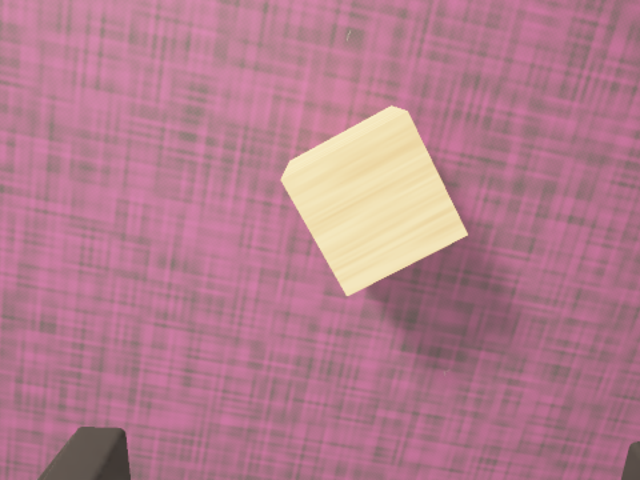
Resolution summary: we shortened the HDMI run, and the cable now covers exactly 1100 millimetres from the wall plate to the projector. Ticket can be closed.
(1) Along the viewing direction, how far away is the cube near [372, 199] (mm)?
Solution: 227
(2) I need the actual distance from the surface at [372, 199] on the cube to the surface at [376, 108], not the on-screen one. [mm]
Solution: 66
